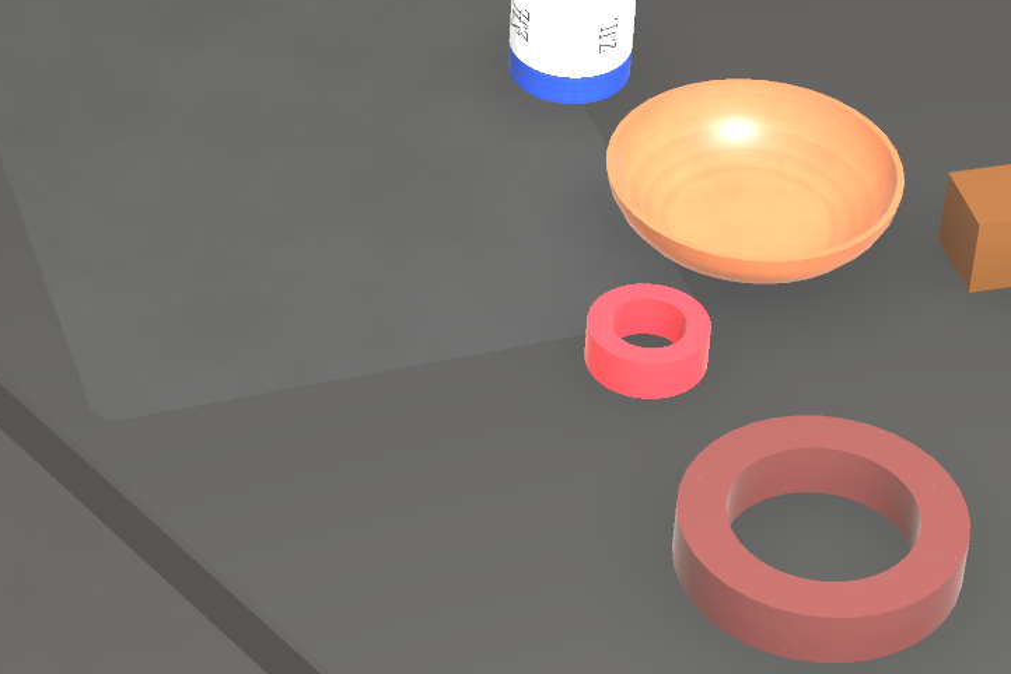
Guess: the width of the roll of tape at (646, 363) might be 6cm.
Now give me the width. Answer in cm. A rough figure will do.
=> about 5cm
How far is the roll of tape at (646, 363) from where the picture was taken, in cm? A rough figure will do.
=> about 145cm
